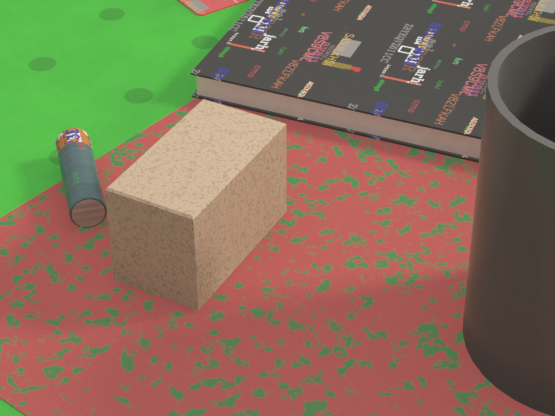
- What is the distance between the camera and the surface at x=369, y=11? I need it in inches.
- Depth: 25 inches.
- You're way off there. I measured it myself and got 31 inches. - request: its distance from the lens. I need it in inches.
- According to the information above, 31 inches.
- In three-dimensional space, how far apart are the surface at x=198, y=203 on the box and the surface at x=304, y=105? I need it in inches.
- I get 6 inches.
